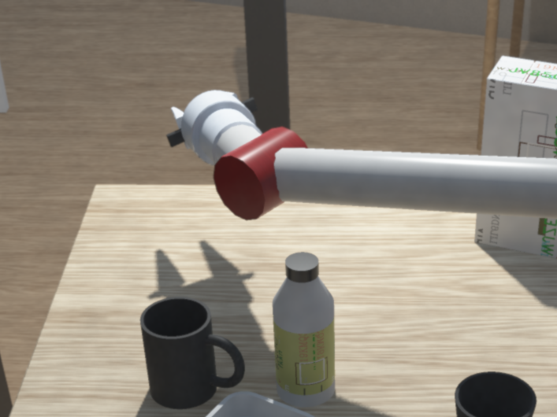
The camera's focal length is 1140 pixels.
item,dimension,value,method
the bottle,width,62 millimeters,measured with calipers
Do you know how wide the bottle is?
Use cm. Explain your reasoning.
Real size = 6.2 cm (given)
No estimate is needed, so the answer is 6.2 cm.
